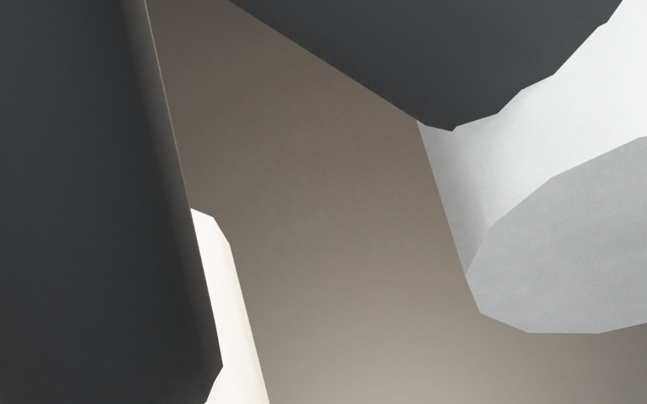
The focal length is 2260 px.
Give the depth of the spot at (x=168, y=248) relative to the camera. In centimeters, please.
Approximately 70.8 centimetres
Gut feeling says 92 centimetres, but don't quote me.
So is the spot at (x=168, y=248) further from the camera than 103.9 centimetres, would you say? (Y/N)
N
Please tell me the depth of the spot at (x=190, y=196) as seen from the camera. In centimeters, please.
Approximately 108.2 centimetres
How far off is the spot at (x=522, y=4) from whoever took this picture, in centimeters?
Approximately 56.3 centimetres
